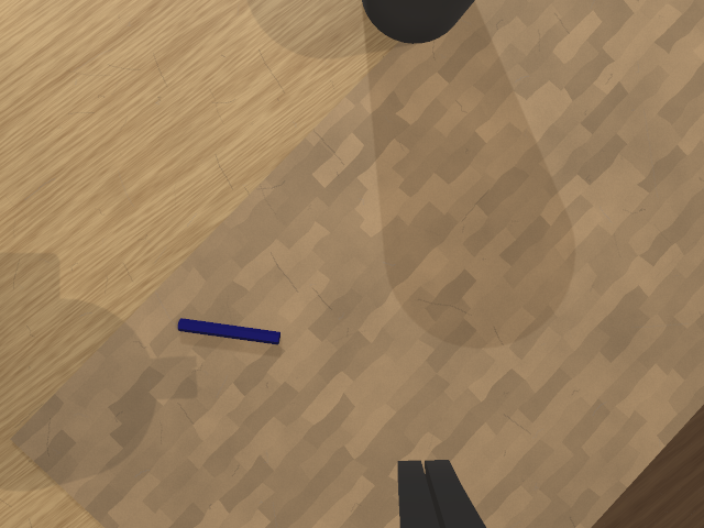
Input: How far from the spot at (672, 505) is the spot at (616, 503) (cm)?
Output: Roughly 11.3 cm.
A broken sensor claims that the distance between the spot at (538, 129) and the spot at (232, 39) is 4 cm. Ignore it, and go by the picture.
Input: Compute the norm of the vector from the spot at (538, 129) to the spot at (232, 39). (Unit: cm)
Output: ~17.7 cm
